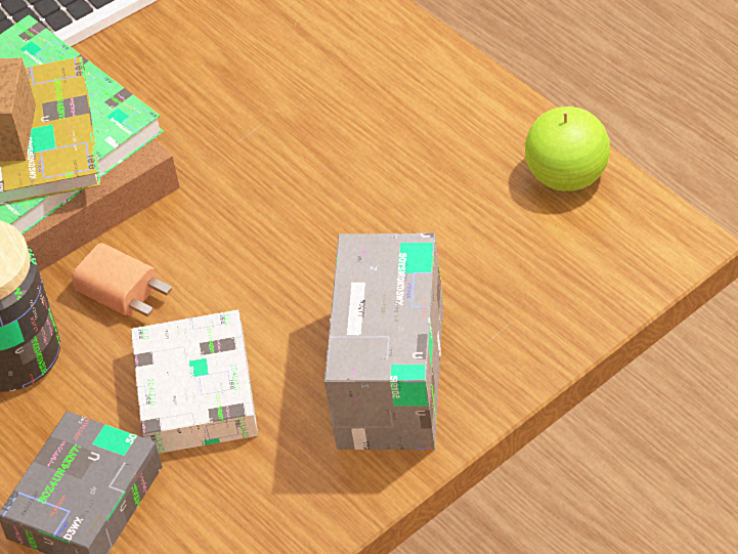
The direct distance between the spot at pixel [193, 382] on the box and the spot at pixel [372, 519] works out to 0.16 m.
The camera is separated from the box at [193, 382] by 1.68 m.
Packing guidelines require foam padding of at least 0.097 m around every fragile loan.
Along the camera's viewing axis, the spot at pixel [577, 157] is 1.75 m out.
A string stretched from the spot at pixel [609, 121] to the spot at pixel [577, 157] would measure 0.91 m.
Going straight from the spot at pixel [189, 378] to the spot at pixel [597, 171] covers 0.33 m.
